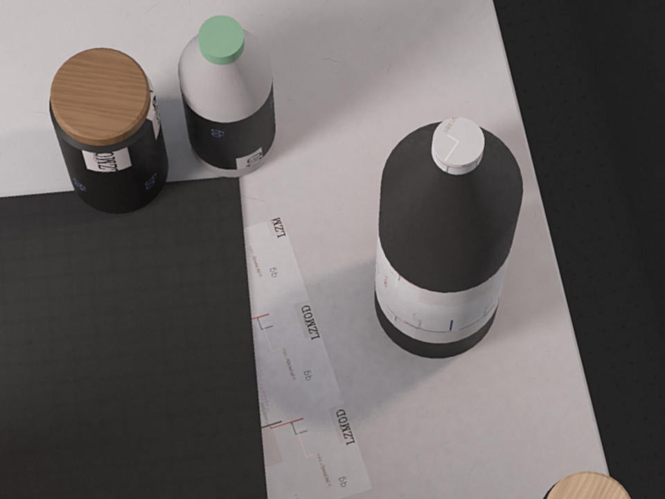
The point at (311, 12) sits 5.5 feet from the camera.
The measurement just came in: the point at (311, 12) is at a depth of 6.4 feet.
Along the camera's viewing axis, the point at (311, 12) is 6.4 feet out.
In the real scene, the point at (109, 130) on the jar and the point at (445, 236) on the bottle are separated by 1 foot, point to point.
